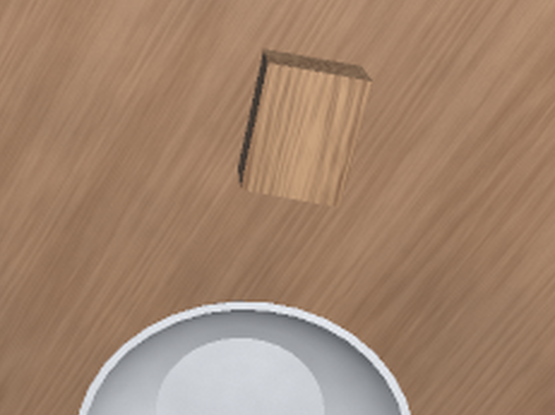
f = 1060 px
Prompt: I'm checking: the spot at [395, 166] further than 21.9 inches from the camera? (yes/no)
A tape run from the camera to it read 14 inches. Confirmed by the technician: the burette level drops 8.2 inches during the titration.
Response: no

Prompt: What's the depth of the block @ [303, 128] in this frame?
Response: ~12.8 inches

